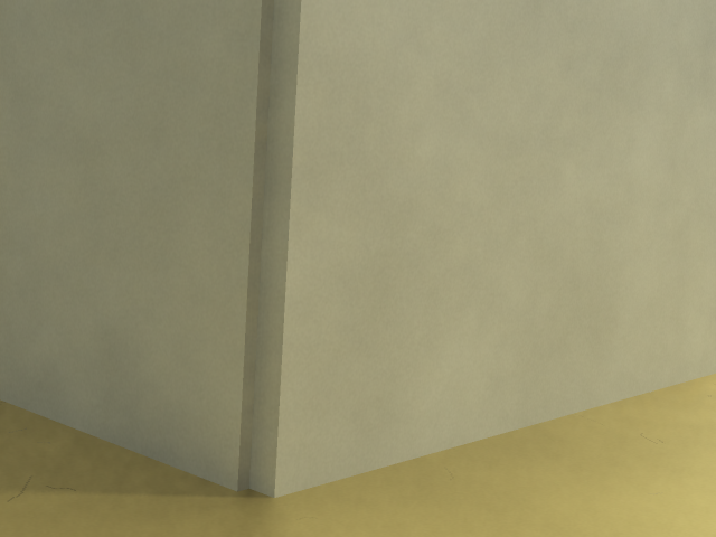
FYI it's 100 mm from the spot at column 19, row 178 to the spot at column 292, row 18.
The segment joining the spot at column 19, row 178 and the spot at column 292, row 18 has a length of 100 mm.
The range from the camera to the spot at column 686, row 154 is 347 mm.
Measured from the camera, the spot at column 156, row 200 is 242 mm away.
